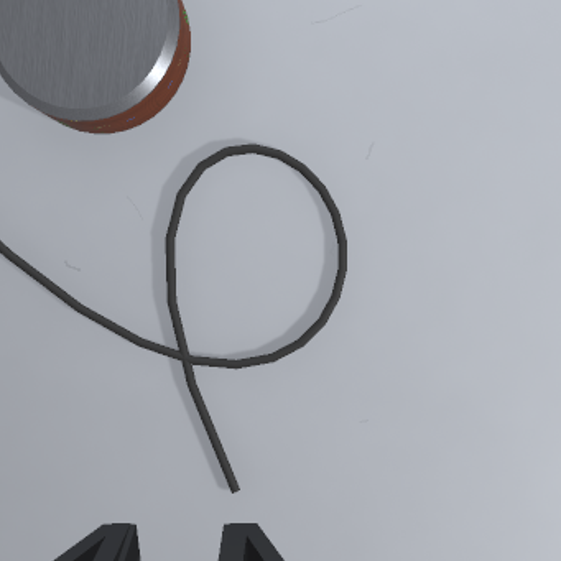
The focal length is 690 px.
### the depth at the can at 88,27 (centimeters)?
Approximately 29.9 centimetres

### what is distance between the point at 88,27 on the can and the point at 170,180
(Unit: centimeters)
Approximately 7.4 centimetres

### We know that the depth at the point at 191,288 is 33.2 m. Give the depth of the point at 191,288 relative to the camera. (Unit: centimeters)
33.2 m can't be right. It looks like about 33.2 centimetres.

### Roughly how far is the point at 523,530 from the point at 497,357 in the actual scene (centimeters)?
Approximately 8.5 centimetres

